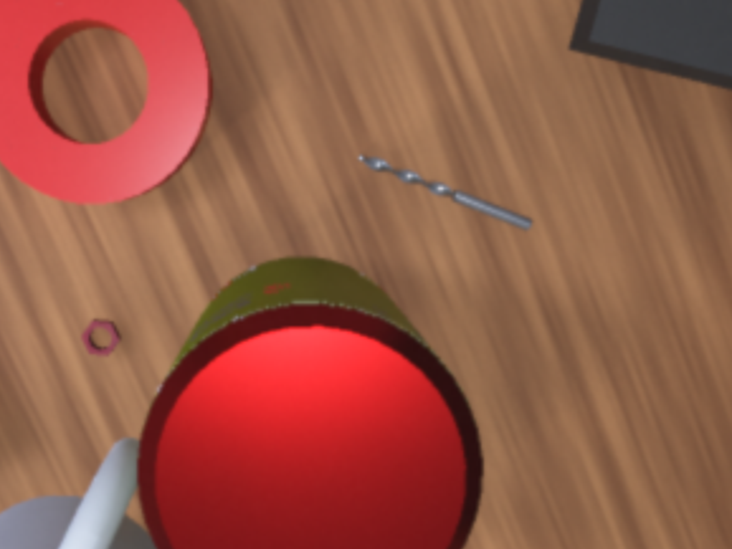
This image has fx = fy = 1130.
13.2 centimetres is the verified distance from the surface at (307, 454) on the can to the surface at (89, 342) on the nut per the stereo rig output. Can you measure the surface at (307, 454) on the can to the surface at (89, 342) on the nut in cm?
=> 13.2 cm
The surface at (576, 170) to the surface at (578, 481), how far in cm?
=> 9.1 cm
